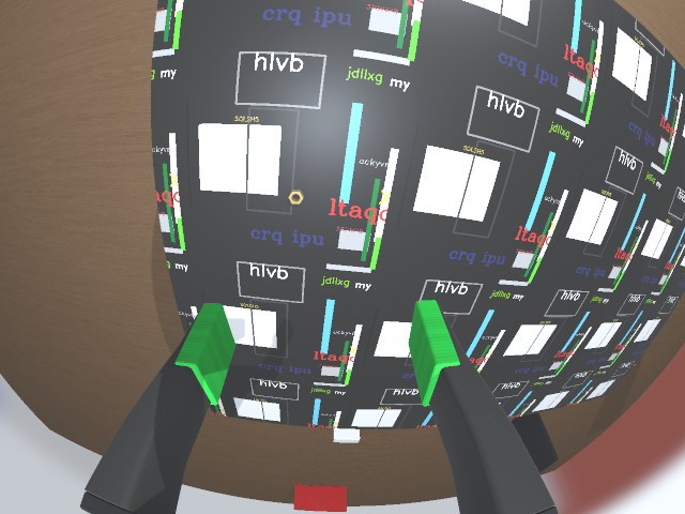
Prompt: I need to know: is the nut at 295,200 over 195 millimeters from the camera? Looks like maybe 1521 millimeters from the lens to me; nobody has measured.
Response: yes

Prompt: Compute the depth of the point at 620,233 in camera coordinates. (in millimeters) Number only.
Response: 321

